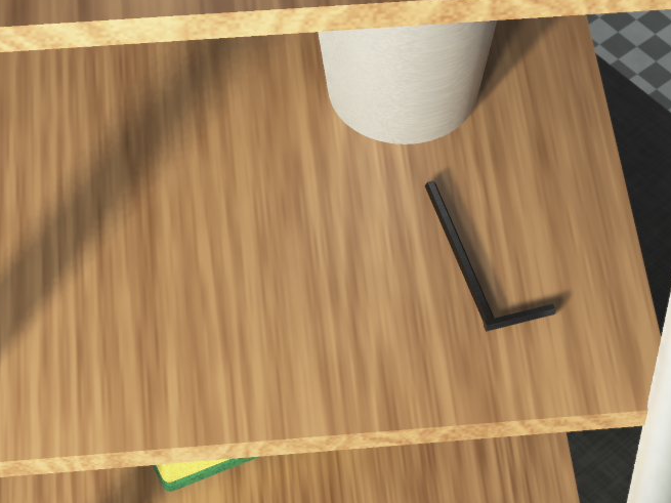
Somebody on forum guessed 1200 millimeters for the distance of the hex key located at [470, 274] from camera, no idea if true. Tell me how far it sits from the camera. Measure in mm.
686 millimeters
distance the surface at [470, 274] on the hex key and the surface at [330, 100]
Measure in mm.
89 millimeters
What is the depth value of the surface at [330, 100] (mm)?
736 millimeters
